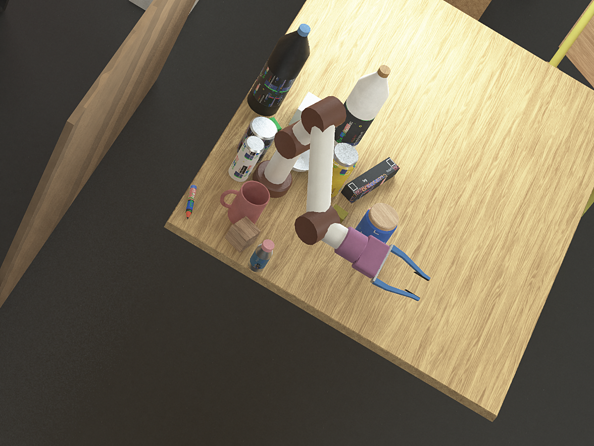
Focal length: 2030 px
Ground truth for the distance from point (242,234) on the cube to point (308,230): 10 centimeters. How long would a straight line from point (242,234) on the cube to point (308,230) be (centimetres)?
10 centimeters

